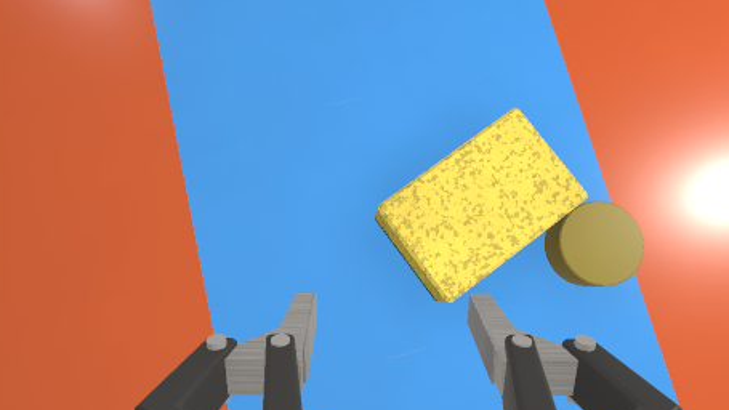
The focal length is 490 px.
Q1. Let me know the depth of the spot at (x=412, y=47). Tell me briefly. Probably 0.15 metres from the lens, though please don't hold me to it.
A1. About 0.317 metres from the camera.

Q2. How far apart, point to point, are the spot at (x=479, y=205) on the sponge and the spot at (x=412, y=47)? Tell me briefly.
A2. Looks like 0.12 metres.

